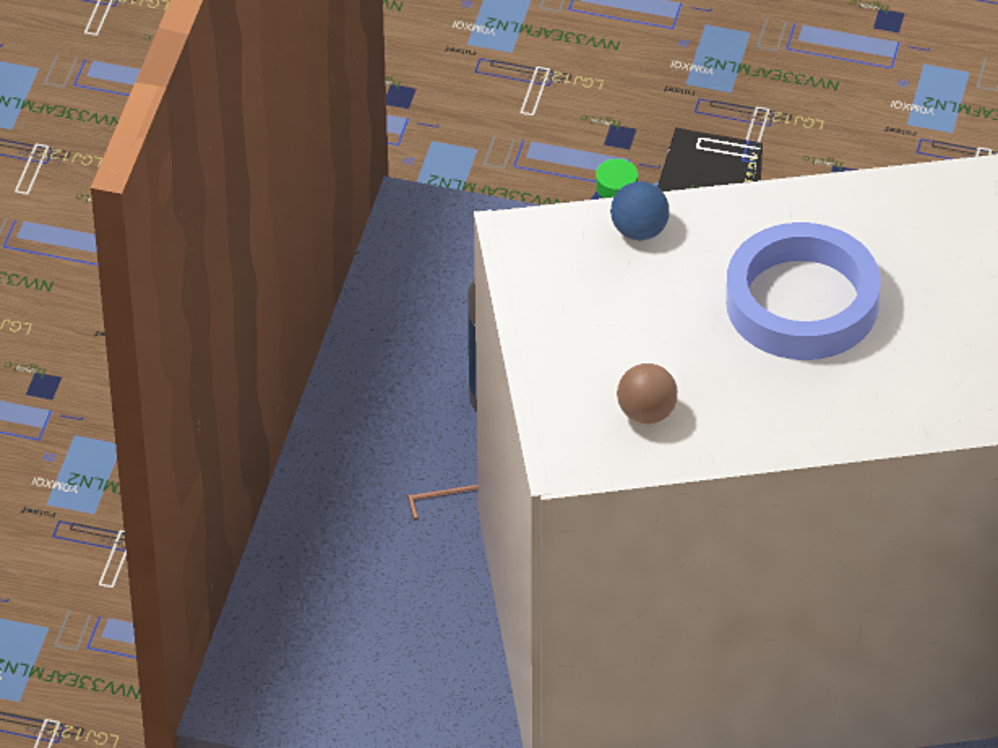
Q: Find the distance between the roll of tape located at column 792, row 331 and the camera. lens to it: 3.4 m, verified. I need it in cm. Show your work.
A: Distance: about 340.0 cm (given)
No estimate is needed, so the answer is 340.0 cm.
